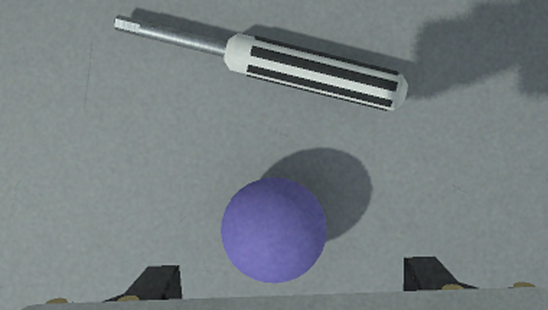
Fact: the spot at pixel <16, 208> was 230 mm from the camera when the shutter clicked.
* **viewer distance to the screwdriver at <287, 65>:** 199 mm
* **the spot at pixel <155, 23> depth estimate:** 205 mm
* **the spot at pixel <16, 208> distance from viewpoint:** 230 mm
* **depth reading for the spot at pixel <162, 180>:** 224 mm
